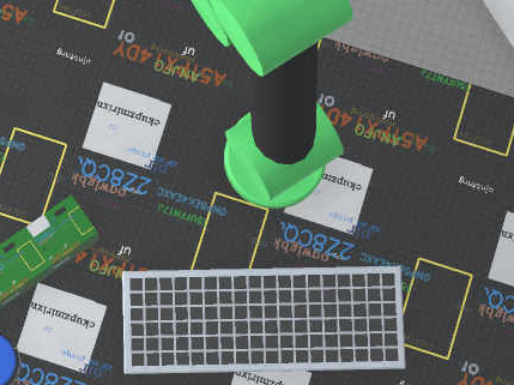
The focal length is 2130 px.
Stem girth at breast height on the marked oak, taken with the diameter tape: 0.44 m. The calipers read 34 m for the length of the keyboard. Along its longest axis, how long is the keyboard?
About 0.36 m, going by the photo. Is 34 m a typo?
